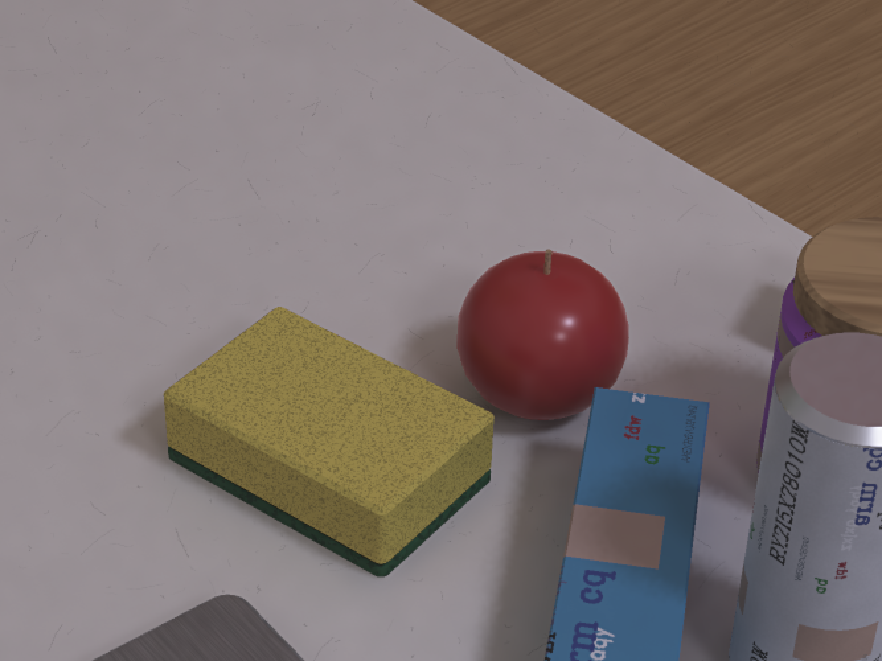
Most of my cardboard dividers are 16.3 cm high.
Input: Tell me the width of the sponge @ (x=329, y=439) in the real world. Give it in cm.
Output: The sponge @ (x=329, y=439): about 7.6 cm.
